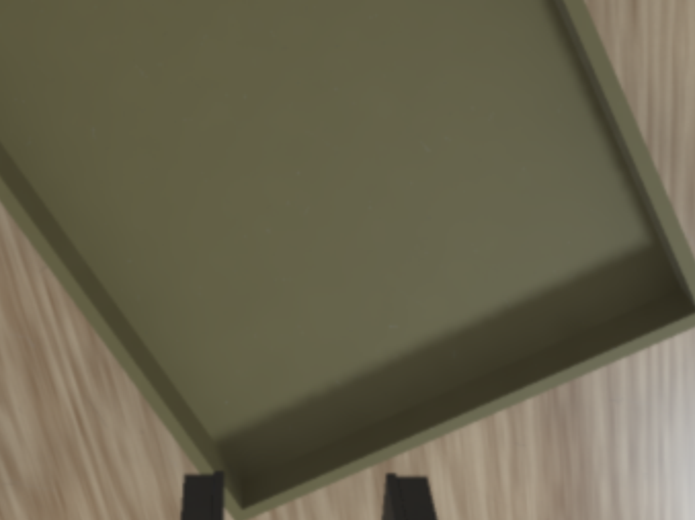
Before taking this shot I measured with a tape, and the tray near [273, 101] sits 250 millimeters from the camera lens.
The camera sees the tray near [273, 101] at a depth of 250 millimeters.
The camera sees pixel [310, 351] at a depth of 282 millimeters.
